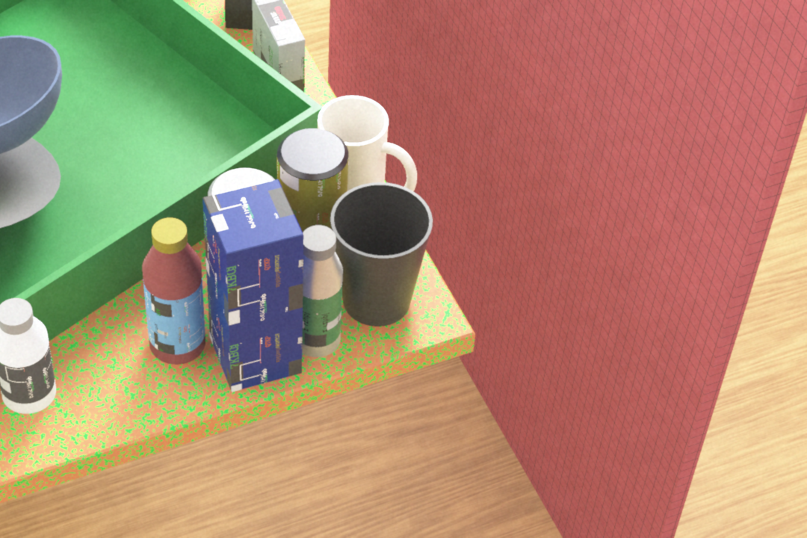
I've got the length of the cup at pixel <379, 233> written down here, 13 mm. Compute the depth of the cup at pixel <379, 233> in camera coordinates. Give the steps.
13 mm can't be right, so I'll go by the picture.
Physical size ≈ 13.2 cm
Opposite edges: (375, 182), (396, 321)
Size in pixels = √((396 - 375)² + (321 - 182)²) = 141 px
Focal length ≈ 1790 px
Depth = focal length · physical size / size in pixels = 1790 · 13.2 / 141 = 167.6 cm
